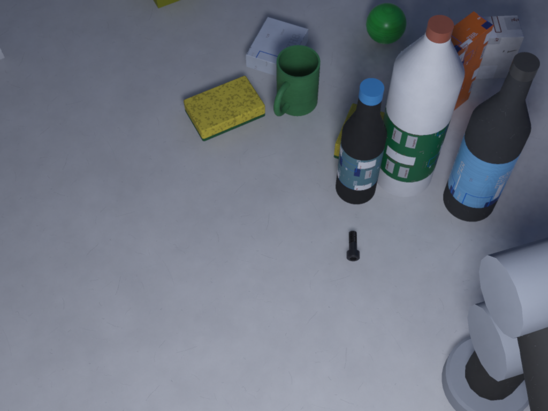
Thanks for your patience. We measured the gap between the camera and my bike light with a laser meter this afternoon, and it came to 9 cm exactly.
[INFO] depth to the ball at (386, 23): 121 cm
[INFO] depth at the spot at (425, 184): 110 cm
